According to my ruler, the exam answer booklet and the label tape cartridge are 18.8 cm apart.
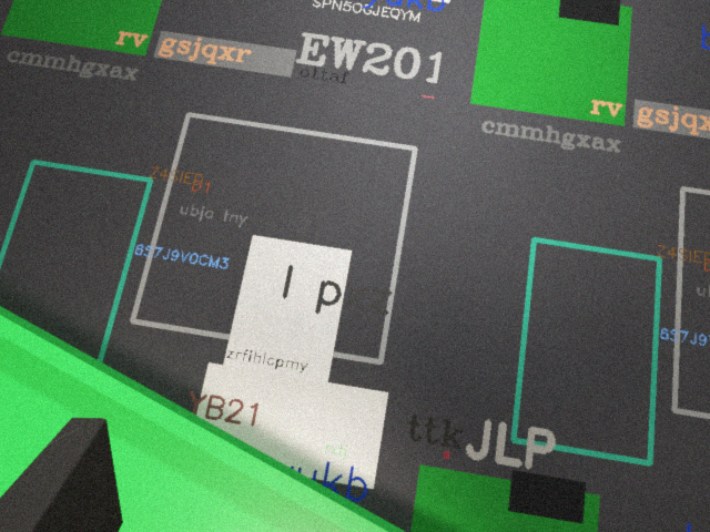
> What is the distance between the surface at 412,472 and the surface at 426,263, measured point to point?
8.3 cm
